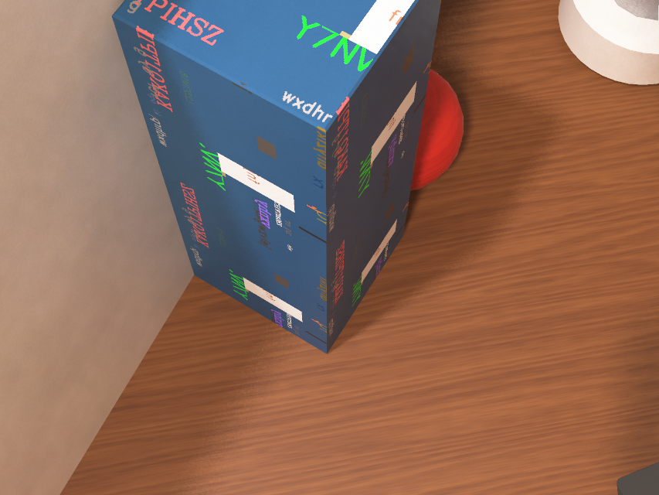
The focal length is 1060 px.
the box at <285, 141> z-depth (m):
0.305
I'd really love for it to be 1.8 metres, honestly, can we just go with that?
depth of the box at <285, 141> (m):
0.305
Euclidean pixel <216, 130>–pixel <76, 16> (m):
0.06
